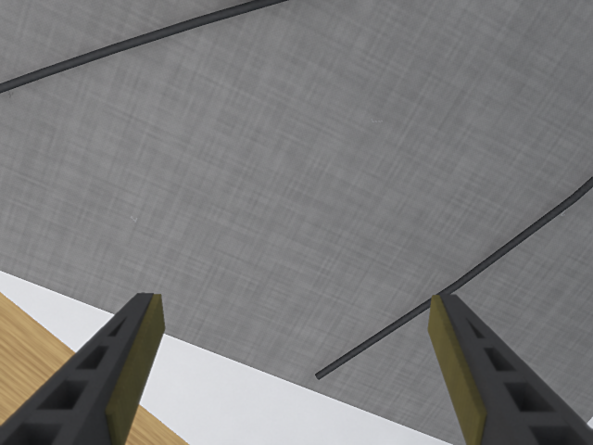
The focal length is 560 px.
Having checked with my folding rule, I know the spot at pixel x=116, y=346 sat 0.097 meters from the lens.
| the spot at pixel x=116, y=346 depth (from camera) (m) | 0.097 |
